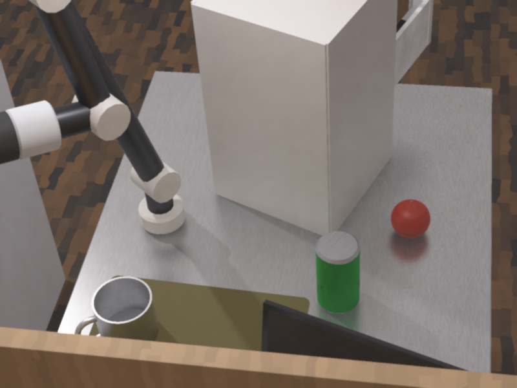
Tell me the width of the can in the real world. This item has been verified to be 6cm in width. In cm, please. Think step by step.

Actual size = 6.0 cm (your figure)
No estimate is needed, so the answer is 6.0 cm.
